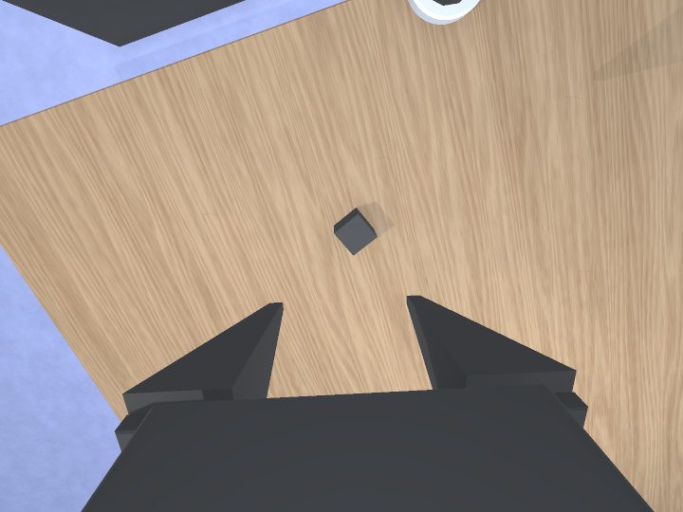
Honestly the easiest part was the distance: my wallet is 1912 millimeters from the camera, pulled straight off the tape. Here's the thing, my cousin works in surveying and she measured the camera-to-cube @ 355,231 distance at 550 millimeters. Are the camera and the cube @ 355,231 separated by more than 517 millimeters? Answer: yes
